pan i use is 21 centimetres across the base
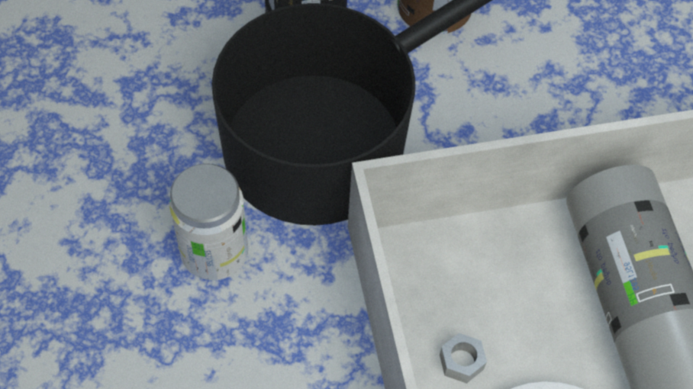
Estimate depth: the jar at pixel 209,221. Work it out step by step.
Physical span ≈ 6.6 cm
Edge pixels: (173, 225), (244, 218)
Span in the image = sqrt((244 - 173)^2 + (225 - 218)^2) = 71 px
Focal length ≈ 1030 px
Distance = focal length * physical span / span in the image = 1030 * 6.6 / 71 = 95.7 cm
